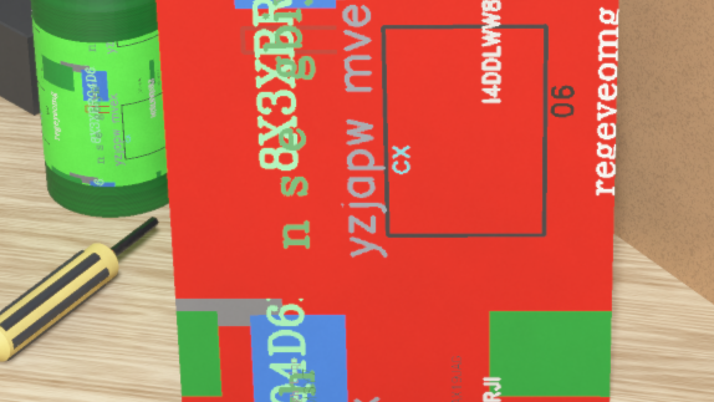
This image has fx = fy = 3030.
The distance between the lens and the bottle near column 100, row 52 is 47.2 inches.
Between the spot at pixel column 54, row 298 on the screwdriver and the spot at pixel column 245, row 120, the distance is 5.9 inches.
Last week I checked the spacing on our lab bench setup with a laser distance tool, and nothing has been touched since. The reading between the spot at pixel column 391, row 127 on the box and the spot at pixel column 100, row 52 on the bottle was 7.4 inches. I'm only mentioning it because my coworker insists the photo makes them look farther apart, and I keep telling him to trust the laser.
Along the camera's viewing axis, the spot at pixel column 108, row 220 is 48.7 inches out.
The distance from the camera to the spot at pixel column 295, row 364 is 43.6 inches.
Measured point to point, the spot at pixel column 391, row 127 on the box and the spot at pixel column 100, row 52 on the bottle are 7.4 inches apart.
